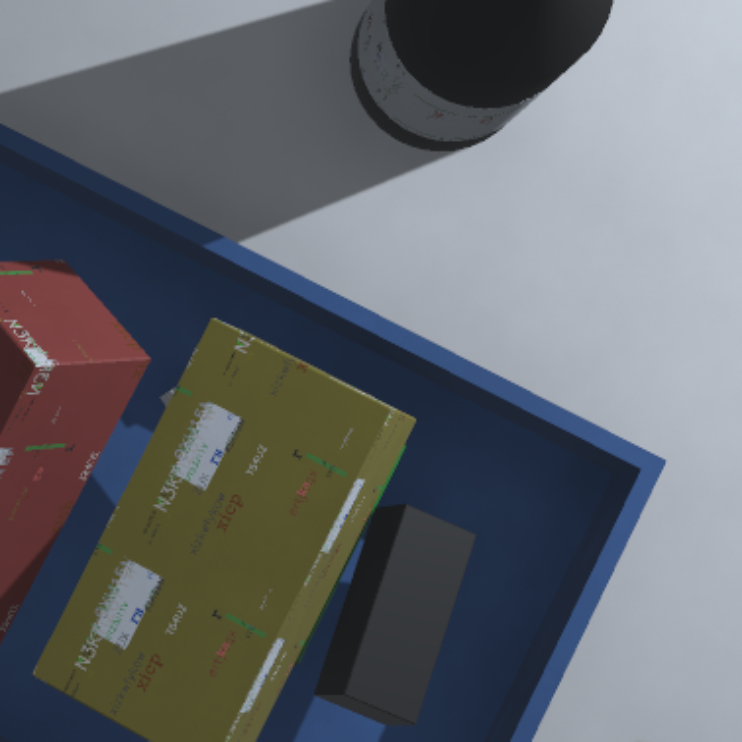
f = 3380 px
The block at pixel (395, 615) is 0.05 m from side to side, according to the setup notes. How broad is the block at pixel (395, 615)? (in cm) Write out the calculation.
Real size ~ 5.0 cm, as given
Answer: 5.0 cm
